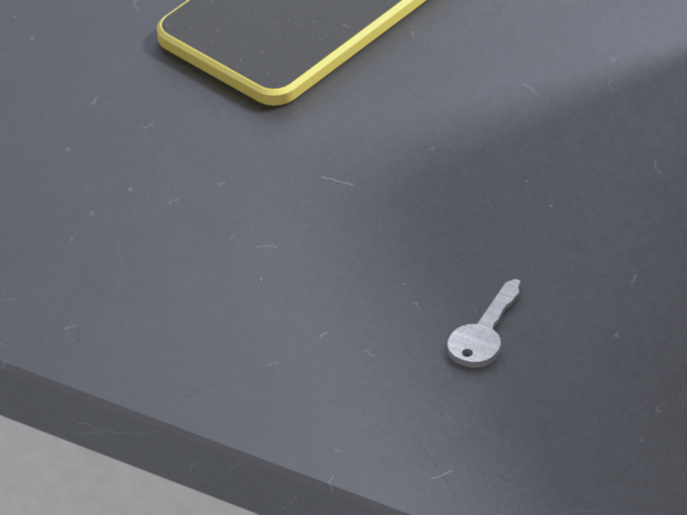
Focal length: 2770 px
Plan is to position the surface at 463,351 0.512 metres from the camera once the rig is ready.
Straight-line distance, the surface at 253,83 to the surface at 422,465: 0.203 metres.
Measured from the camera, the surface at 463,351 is 0.974 metres away.
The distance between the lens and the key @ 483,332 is 0.979 metres.
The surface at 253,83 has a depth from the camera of 1.075 metres.
